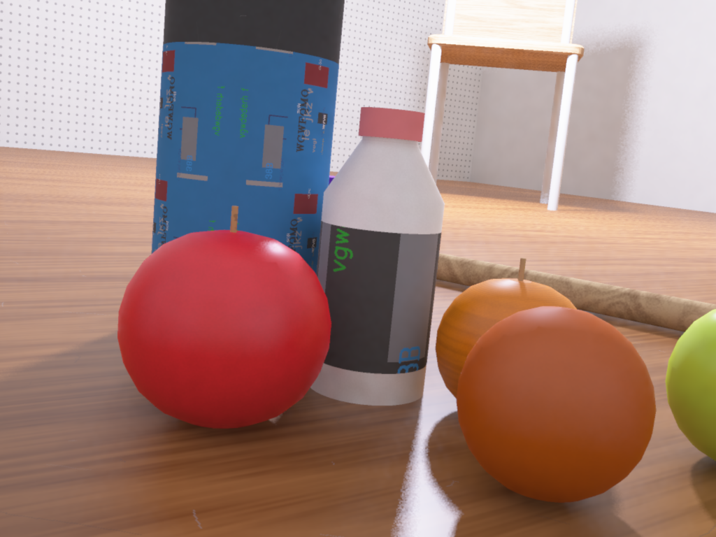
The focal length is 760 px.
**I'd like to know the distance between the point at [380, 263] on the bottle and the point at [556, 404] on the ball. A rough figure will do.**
0.12 m.

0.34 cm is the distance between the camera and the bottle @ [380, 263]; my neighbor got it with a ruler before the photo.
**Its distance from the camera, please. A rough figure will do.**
0.34 cm can't be right. It looks like about 0.34 m.

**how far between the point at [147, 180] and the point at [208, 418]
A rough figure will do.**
1.59 m.

